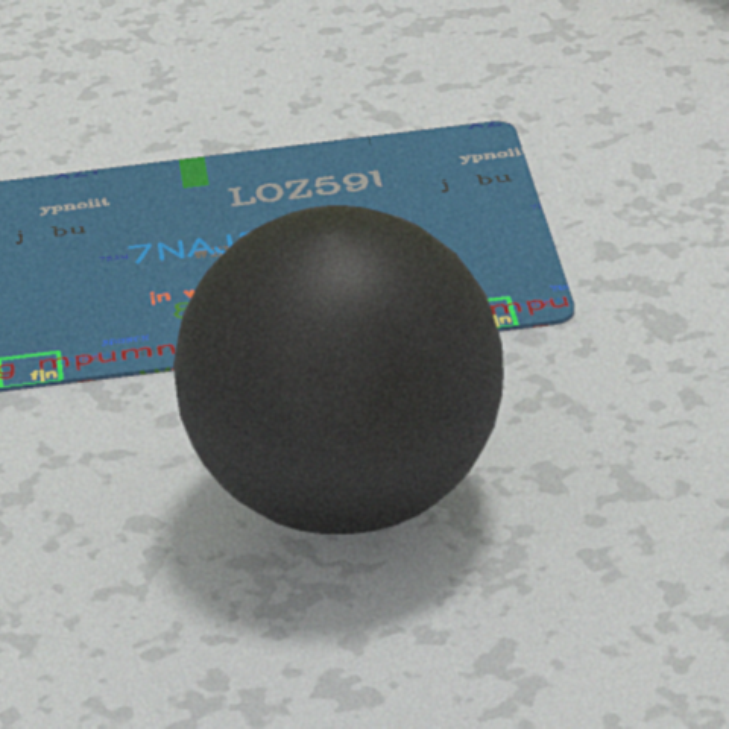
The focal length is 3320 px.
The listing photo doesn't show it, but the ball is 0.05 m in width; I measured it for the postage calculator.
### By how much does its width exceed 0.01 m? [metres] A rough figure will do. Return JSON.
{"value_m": 0.04}

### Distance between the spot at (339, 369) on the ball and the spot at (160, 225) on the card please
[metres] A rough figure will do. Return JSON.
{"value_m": 0.12}

